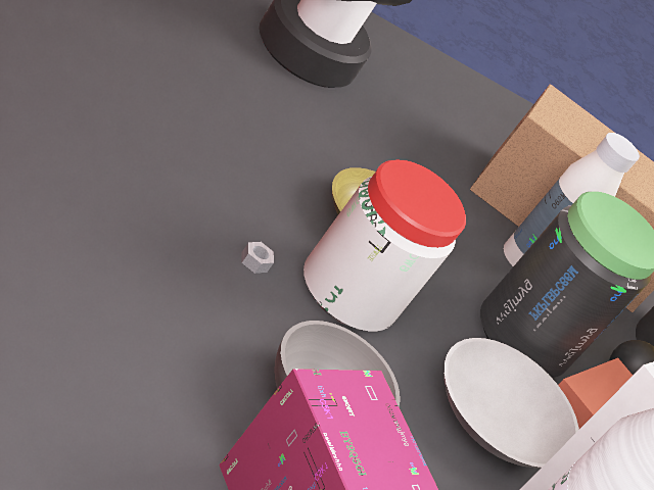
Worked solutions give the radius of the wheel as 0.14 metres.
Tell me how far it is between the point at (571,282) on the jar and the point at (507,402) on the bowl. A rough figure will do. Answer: 0.1 metres
